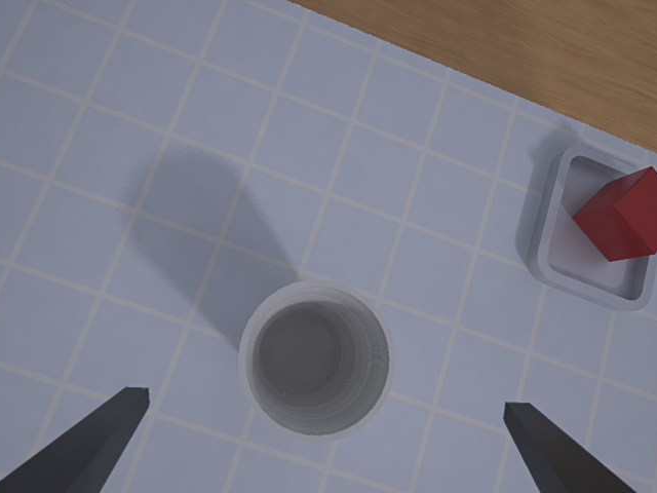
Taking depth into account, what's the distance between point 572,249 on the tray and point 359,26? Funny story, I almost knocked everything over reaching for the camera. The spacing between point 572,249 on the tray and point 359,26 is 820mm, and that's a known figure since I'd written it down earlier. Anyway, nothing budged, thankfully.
820mm
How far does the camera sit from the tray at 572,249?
~319mm
